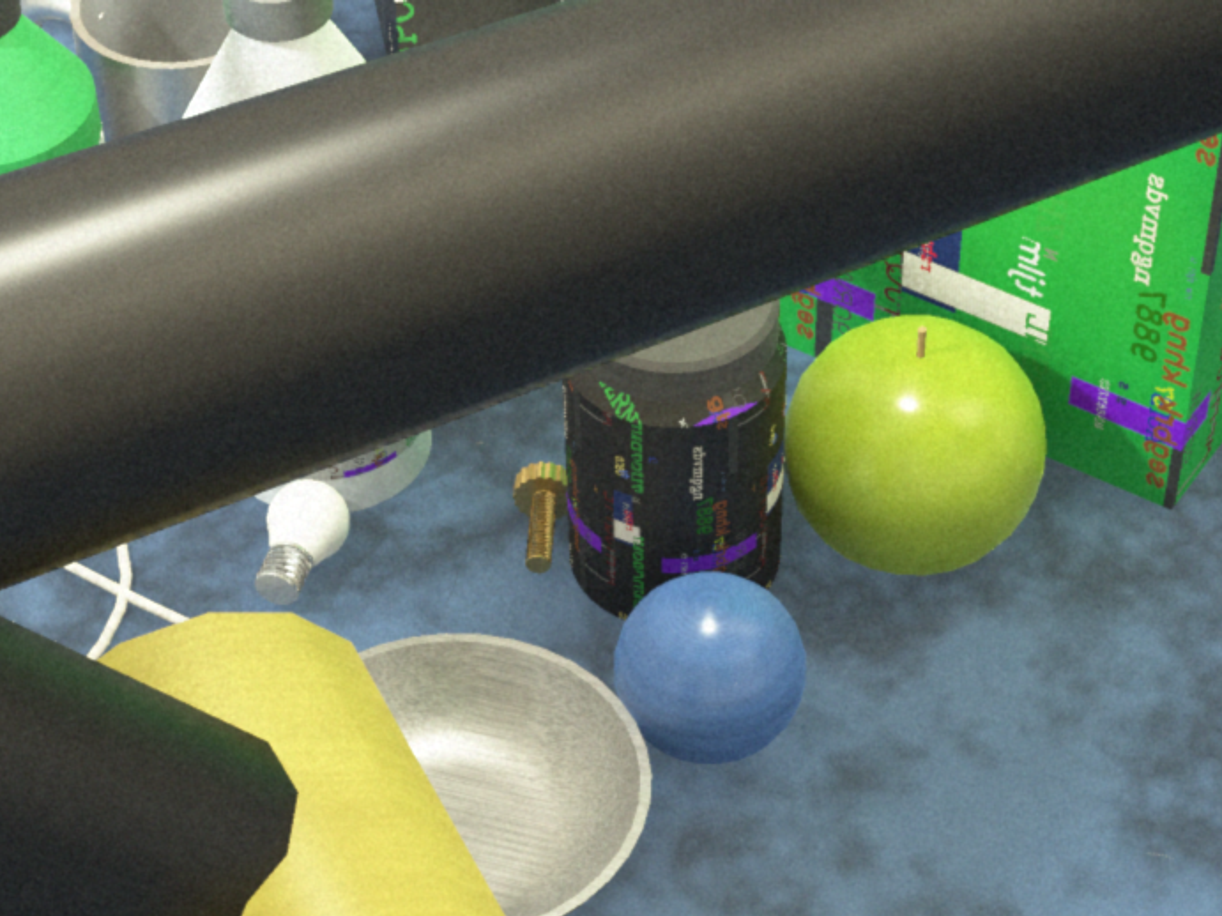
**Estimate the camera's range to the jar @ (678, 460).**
Roughly 87.8cm.

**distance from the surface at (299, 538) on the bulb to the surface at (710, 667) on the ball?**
Roughly 14.7cm.

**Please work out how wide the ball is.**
Roughly 5.3cm.

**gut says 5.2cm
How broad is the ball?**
Roughly 5.3cm.

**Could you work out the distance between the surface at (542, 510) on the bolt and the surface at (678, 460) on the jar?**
Roughly 8.6cm.

